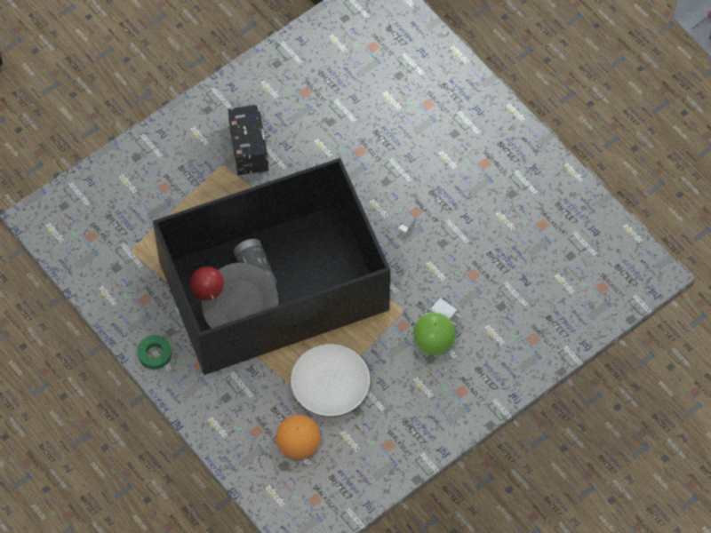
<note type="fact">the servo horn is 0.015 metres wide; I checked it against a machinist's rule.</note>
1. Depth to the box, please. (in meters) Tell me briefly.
Relative to the camera, the box sits at a depth of 4.55 metres.
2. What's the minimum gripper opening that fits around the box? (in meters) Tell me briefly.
The width of the box is 0.06 metres.
